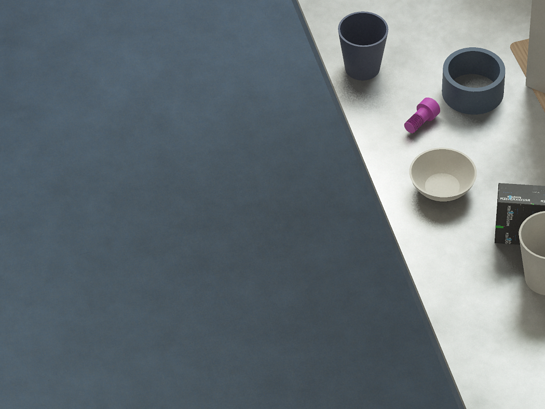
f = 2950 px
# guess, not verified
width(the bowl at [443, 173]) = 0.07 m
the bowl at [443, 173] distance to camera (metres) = 4.22
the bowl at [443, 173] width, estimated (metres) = 0.09
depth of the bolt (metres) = 4.27
